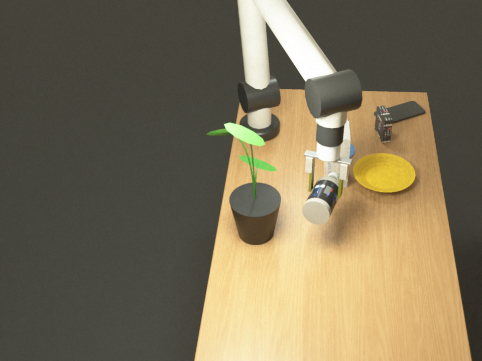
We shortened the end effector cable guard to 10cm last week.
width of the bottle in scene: 7cm.
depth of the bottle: 181cm.
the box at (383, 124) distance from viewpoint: 220cm.
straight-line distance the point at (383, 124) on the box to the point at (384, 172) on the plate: 16cm.
